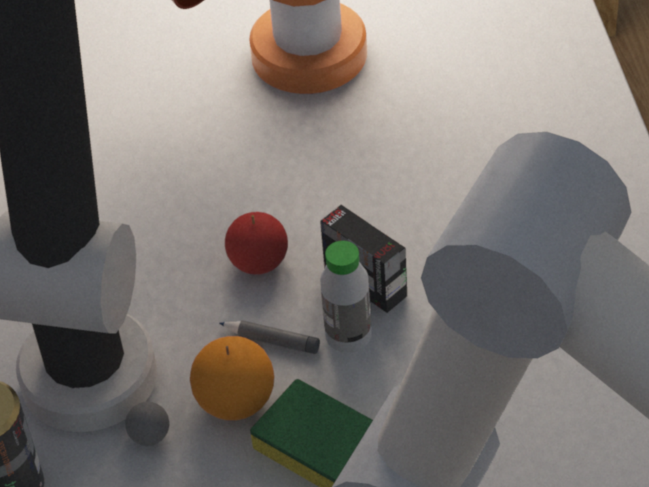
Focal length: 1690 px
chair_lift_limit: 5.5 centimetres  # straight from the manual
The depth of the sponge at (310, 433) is 150.7 centimetres.
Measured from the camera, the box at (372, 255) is 158.7 centimetres away.
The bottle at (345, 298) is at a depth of 154.4 centimetres.
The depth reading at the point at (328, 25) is 181.6 centimetres.
